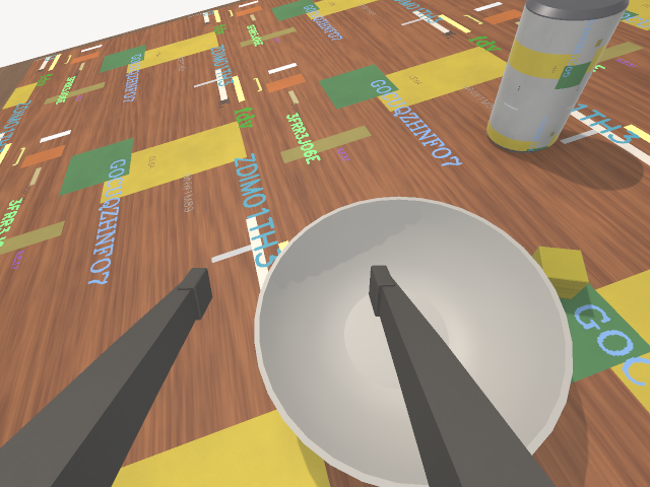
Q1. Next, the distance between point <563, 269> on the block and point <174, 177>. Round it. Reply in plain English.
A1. The vector from point <563, 269> on the block to point <174, 177> has a length of 0.39 meters.

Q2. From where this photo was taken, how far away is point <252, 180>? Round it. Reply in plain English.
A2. The distance between the lens and point <252, 180> is 0.35 meters.

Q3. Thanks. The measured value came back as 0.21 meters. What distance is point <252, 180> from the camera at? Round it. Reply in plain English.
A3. Relative to the camera, point <252, 180> sits at a depth of 0.21 meters.

